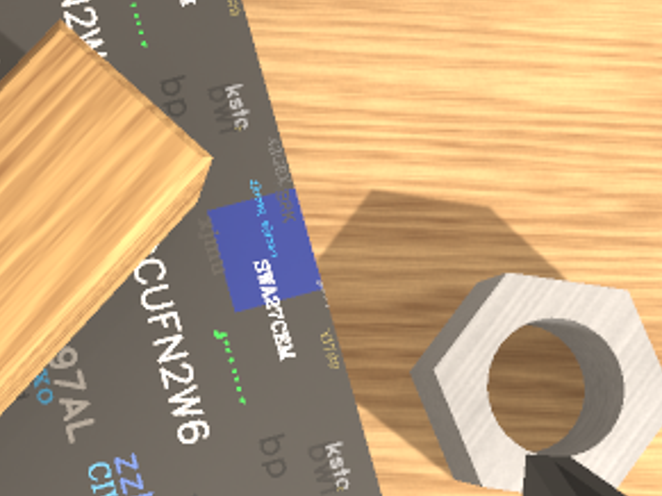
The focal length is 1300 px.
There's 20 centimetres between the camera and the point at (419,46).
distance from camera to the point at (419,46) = 20 centimetres
